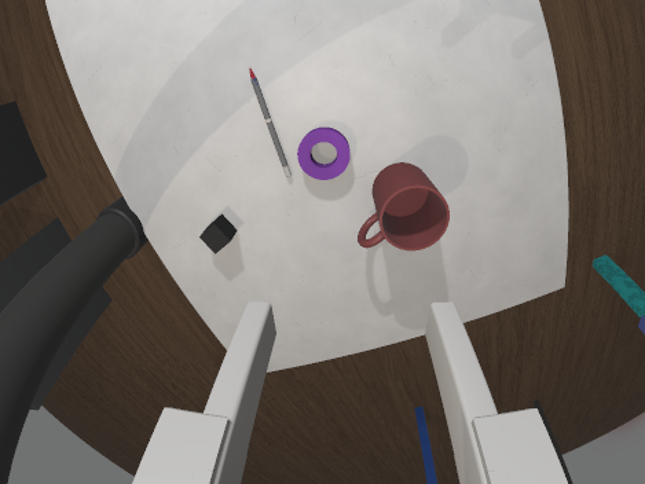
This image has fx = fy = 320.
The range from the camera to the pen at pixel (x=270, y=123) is 36.7 cm.
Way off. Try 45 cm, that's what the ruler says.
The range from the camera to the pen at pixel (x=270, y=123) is 45 cm.
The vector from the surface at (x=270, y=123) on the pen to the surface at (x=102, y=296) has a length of 211.5 cm.
